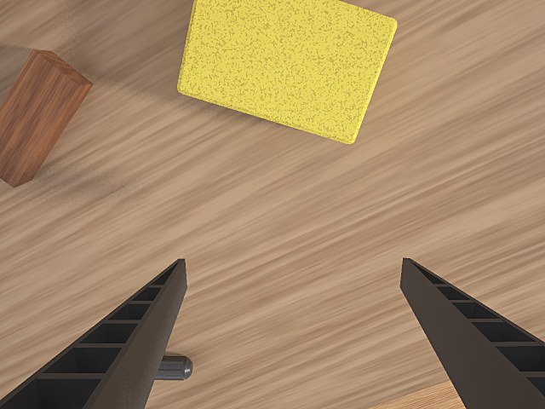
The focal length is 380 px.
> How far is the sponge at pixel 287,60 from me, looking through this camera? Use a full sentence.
The sponge at pixel 287,60 has a depth from the camera of 180 millimetres.
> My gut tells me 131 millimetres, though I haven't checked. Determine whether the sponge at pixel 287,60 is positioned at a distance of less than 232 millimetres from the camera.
yes
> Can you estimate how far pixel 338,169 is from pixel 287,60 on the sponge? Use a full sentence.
The direct distance between pixel 287,60 on the sponge and pixel 338,169 works out to 80 millimetres.
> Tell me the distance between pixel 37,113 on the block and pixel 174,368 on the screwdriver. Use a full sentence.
A straight line from pixel 37,113 on the block to pixel 174,368 on the screwdriver would be 190 millimetres long.
